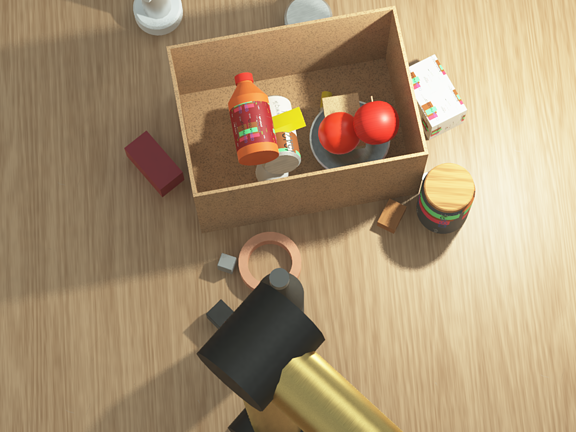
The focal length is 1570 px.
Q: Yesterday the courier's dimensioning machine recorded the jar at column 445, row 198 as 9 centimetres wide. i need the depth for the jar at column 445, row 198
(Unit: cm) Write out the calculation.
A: Actual span ≈ 9.0 cm, as given
Edge pixels: (420, 189), (470, 206)
Span in the image = √((470 − 420)² + (206 − 189)²) = 53 px
Distance from the camera = focal length × actual span / span in the image = 1570 × 9.0 / 53 = 266.6 cm
